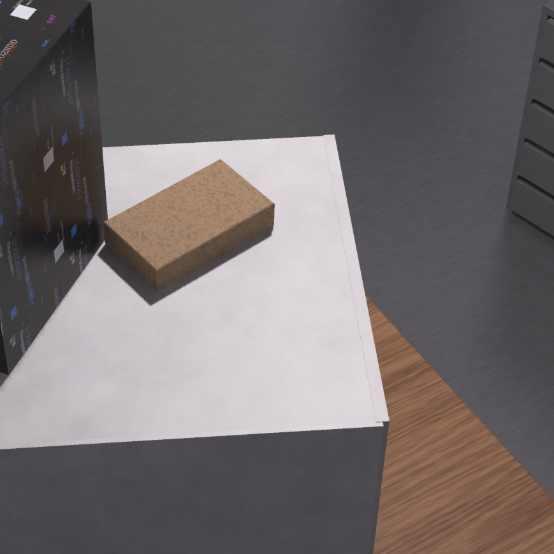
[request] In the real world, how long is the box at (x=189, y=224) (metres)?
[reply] 0.114 m
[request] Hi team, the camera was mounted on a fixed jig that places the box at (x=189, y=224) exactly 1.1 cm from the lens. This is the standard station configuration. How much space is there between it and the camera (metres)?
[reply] That 1.1 cm doesn't fit this picture. I'd estimate 1.126 m.
